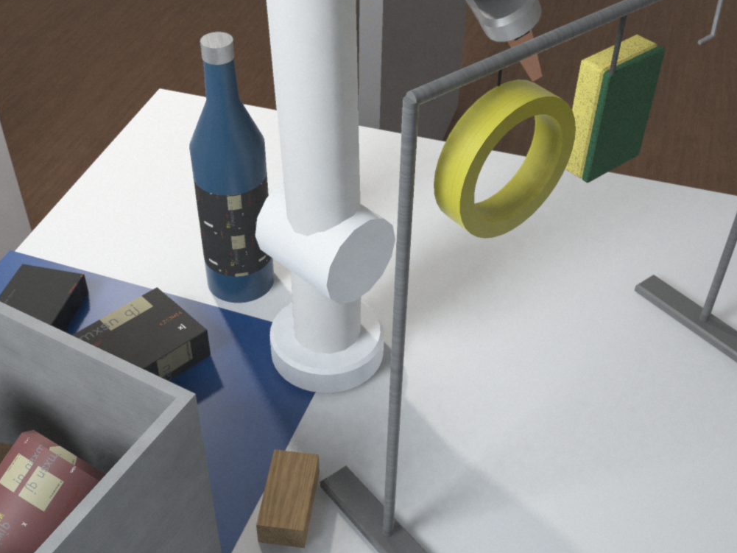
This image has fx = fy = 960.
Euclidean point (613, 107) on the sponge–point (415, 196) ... 54 cm
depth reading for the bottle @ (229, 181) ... 95 cm
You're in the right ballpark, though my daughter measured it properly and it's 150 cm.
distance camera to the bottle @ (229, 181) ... 150 cm
